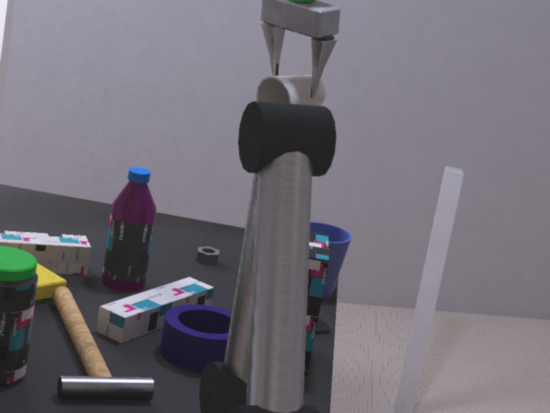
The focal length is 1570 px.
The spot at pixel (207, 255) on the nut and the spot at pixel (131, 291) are 0.18 metres apart.
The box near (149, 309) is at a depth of 2.04 metres.
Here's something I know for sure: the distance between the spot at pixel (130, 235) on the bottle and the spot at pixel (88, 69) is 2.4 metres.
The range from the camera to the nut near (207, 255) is 2.33 metres.
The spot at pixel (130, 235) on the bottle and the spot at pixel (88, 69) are 2.4 metres apart.
